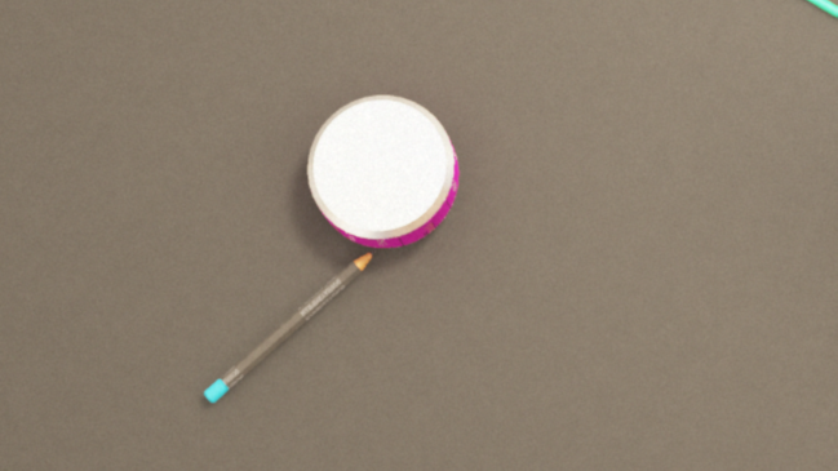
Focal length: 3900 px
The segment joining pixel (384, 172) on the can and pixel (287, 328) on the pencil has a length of 0.4 feet.
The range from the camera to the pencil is 7.4 feet.
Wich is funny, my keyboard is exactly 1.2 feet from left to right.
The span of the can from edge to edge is 0.3 feet.
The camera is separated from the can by 7.4 feet.
